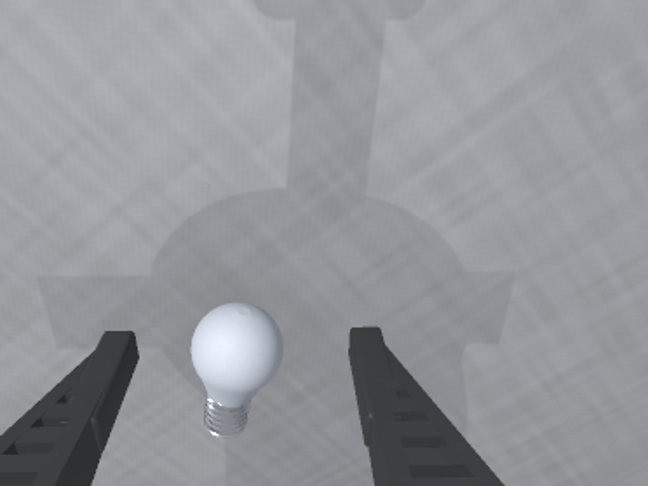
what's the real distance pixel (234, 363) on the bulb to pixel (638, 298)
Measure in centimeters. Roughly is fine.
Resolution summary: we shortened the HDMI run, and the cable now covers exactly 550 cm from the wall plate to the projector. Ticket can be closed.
11

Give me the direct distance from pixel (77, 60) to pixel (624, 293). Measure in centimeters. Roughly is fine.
14

